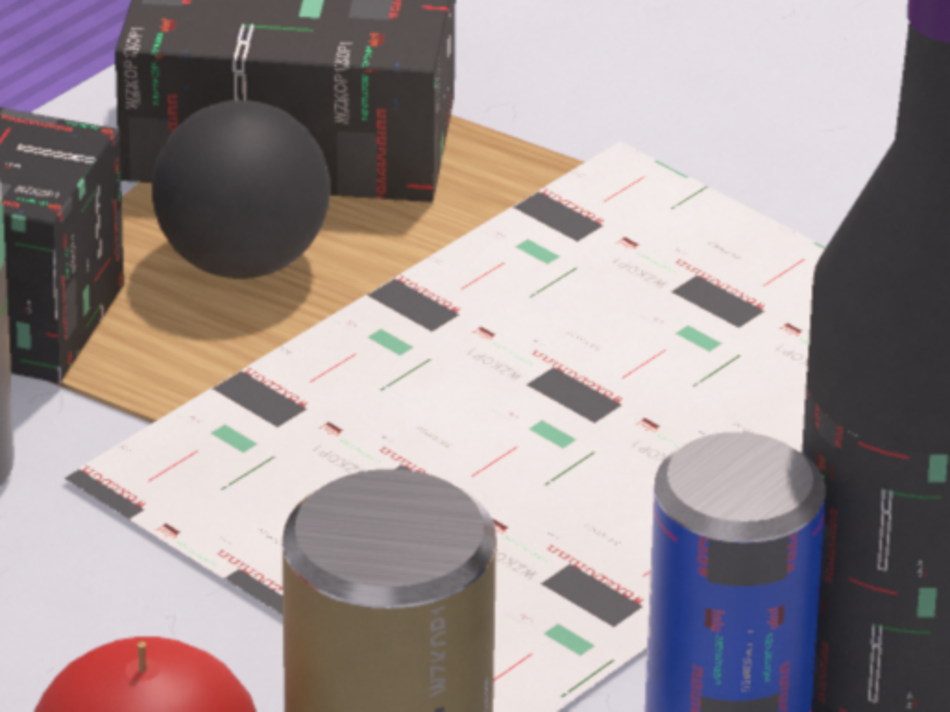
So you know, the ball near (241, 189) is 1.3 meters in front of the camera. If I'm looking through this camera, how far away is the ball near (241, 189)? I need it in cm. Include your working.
Distance from the camera ≈ 130.0 cm (your figure)
No estimate is needed, so the answer is 130.0 cm.
